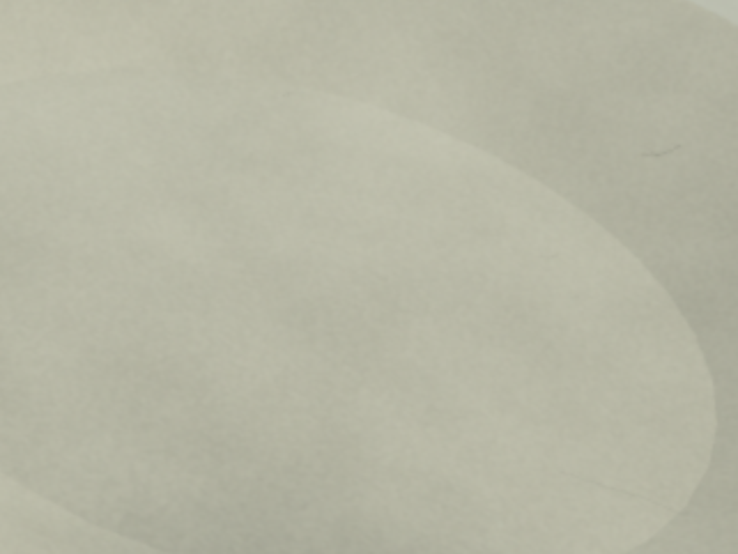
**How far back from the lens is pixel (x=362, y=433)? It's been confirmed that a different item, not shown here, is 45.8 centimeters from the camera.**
It's 23.1 centimeters away.

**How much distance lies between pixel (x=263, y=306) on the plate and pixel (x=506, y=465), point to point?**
Somewhere around 3.5 centimeters.

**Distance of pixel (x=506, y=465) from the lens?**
I'd say 23.3 centimeters.

